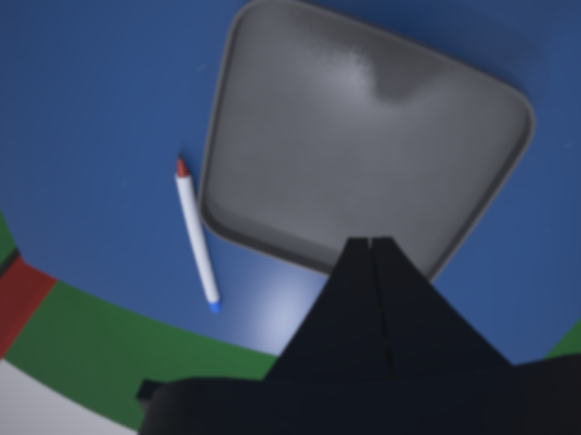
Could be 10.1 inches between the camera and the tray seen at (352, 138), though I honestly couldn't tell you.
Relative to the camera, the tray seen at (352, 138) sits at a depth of 7.3 inches.
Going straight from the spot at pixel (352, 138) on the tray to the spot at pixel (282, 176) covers 1.8 inches.
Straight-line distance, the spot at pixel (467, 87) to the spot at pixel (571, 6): 2.6 inches.
